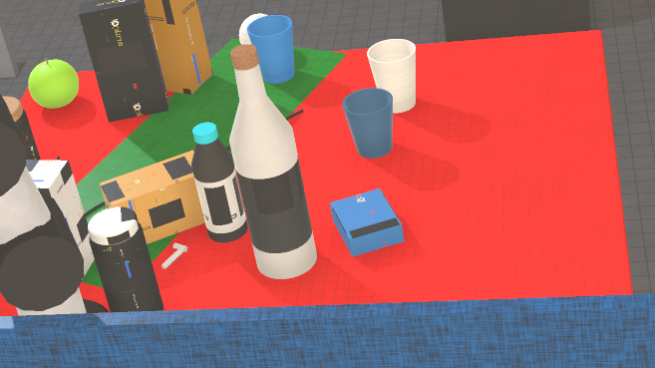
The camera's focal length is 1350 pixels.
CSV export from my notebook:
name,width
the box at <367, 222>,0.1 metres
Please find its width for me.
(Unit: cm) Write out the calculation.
Real size = 10.0 cm, as given
So the width is 10.0 cm.
